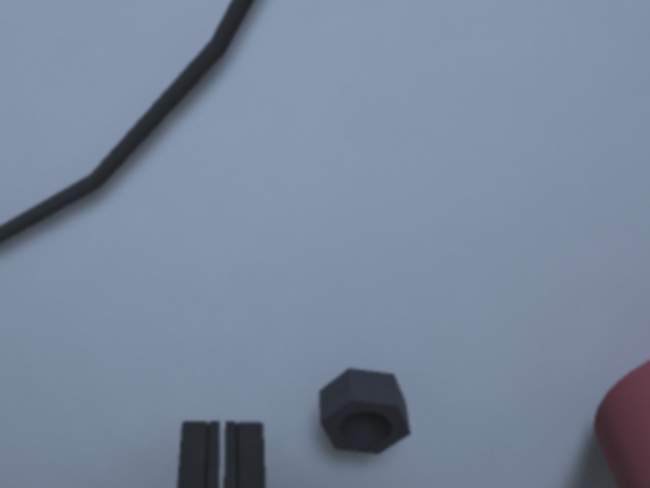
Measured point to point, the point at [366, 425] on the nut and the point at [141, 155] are 12 centimetres apart.
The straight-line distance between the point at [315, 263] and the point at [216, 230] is 3 centimetres.
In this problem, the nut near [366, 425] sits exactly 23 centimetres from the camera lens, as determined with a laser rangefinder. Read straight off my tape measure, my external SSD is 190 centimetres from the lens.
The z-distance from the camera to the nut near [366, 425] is 23 centimetres.
